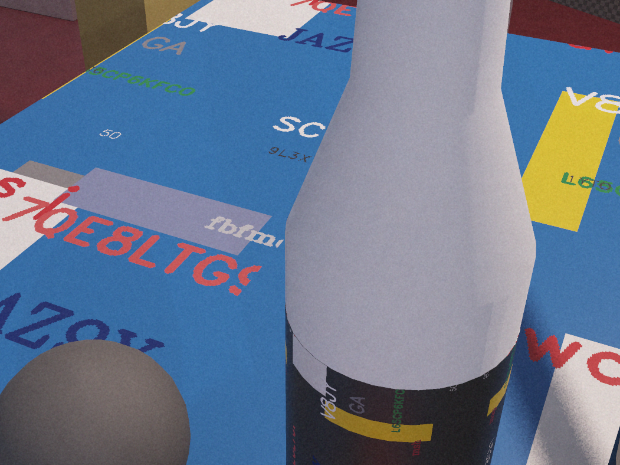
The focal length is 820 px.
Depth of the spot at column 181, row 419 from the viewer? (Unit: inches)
10.6 inches
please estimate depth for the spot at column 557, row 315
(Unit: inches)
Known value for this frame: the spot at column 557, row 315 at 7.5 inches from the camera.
7.5 inches
